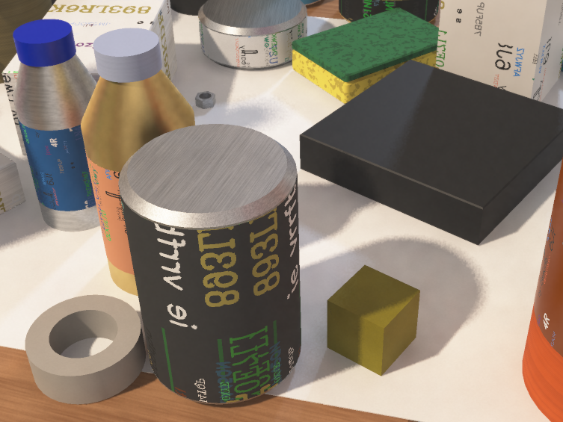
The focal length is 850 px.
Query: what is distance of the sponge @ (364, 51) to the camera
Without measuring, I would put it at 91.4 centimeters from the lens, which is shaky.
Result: About 62.2 centimeters.
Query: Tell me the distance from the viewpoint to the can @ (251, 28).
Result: About 63.5 centimeters.
